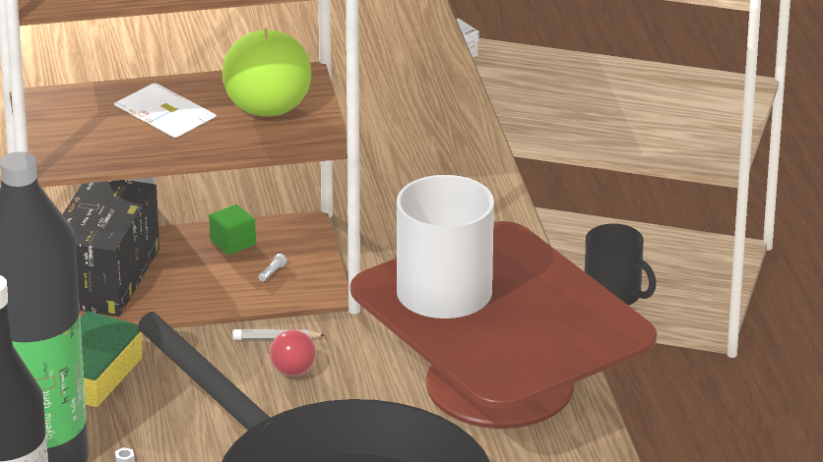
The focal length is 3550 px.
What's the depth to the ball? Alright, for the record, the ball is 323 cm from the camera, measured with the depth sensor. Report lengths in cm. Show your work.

Depth ≈ 323.0 cm (your figure)
No estimate is needed, so the answer is 323.0 cm.
